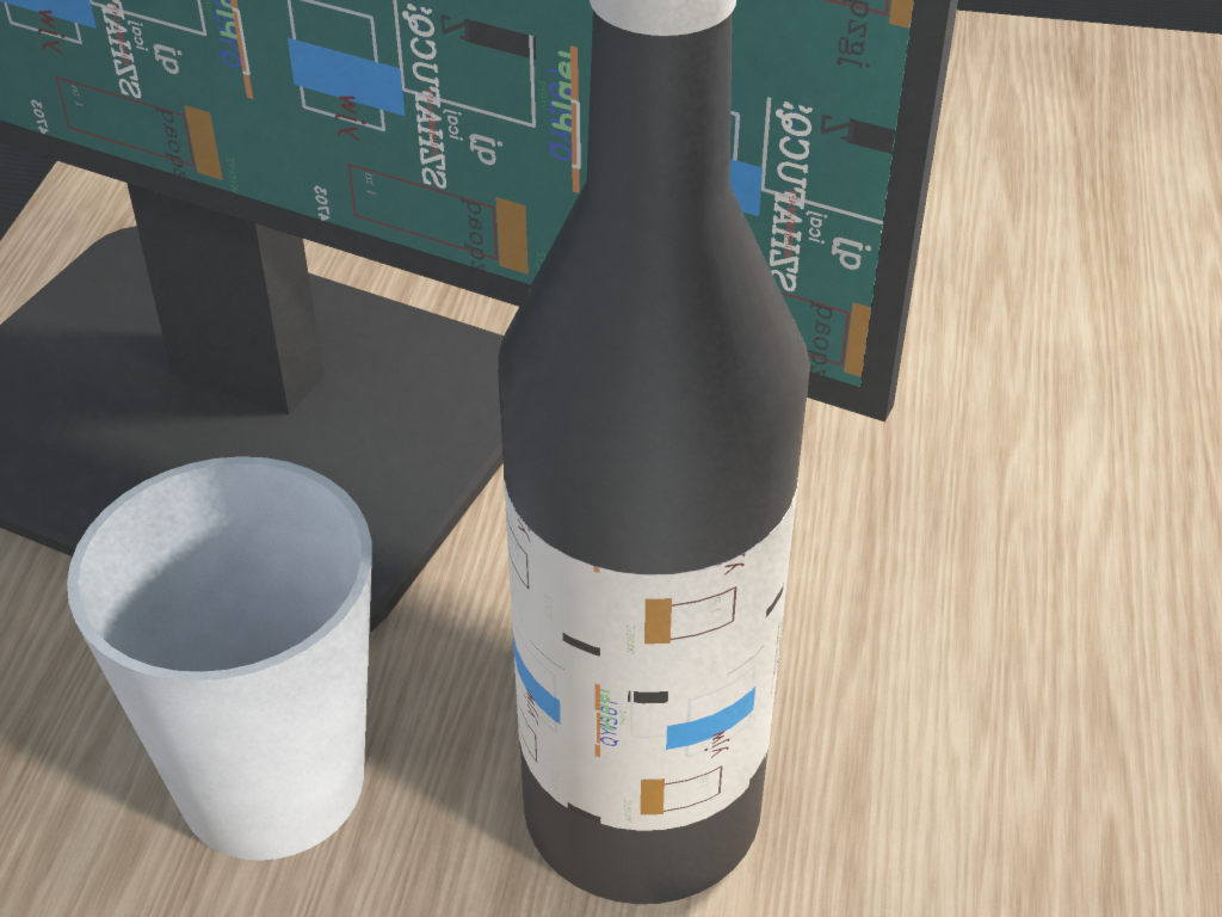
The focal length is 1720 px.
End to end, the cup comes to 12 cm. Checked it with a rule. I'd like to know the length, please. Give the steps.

Actual span = 12.0 cm (your figure)
So the length is 12.0 cm.
